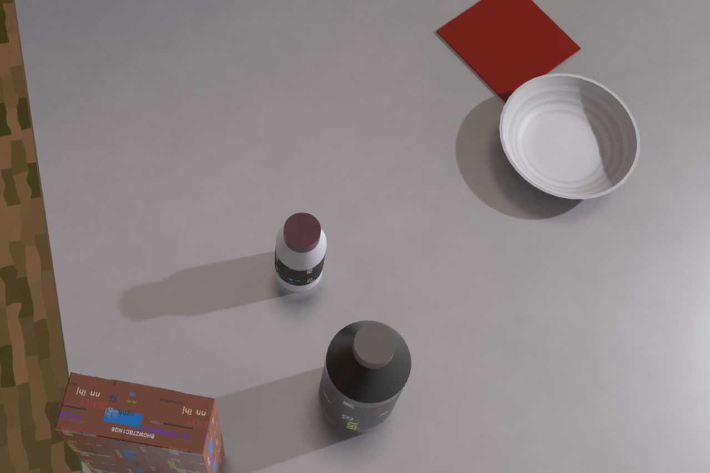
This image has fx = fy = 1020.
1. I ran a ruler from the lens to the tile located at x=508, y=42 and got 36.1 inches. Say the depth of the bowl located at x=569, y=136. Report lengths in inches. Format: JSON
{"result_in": 34.8}
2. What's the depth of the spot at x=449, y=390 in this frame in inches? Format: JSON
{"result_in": 31.1}
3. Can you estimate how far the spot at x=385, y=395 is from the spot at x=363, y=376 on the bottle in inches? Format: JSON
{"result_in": 1}
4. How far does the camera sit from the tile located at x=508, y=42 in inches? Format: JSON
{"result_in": 36.1}
